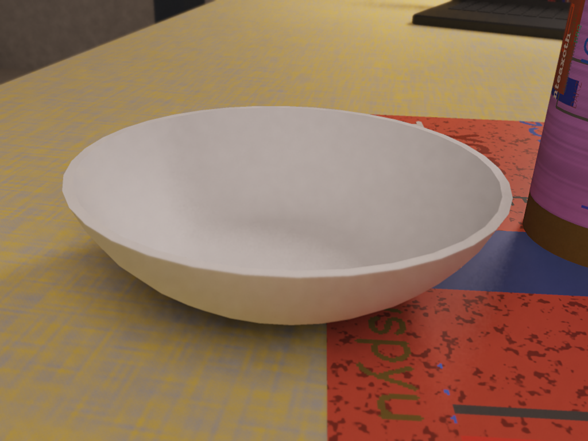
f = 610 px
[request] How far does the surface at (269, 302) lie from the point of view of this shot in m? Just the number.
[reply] 0.148
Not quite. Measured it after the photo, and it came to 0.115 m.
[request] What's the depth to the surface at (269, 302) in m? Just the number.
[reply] 0.115
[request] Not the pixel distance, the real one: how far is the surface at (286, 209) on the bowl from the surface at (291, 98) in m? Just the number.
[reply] 0.148
